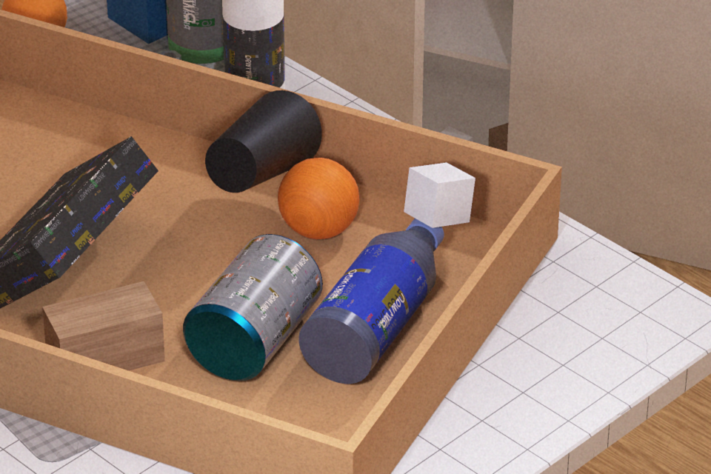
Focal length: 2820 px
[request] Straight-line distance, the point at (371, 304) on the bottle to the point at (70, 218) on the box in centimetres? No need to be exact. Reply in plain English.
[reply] Straight-line distance, the point at (371, 304) on the bottle to the point at (70, 218) on the box: 26 cm.
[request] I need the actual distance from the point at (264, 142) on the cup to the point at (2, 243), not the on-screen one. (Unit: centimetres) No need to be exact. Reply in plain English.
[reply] From the point at (264, 142) on the cup to the point at (2, 243) it is 23 cm.
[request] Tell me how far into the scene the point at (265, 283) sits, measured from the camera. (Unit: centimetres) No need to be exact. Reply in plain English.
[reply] The point at (265, 283) sits 225 cm from the camera.
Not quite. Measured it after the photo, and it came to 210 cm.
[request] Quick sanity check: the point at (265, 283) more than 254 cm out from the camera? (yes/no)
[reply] no
